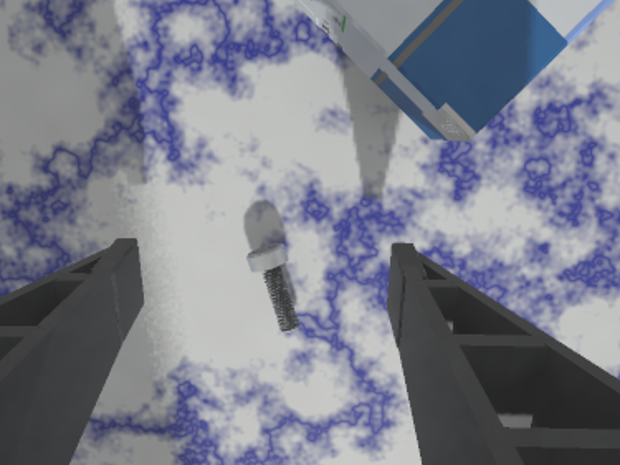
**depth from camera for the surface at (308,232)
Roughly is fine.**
6 inches

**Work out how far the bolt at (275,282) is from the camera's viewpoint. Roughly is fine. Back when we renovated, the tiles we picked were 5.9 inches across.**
6 inches

